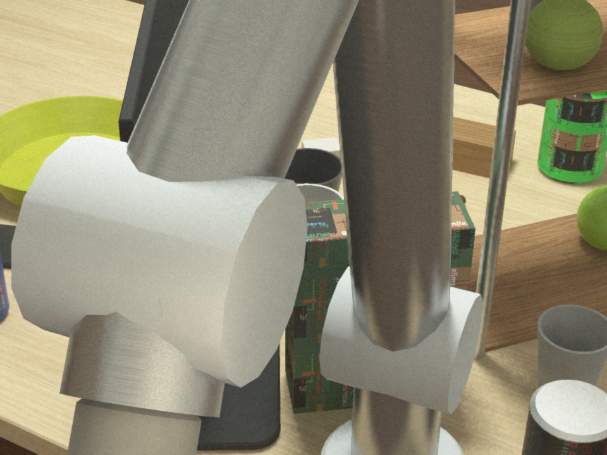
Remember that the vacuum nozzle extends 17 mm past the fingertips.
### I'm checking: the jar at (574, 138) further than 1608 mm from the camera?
no

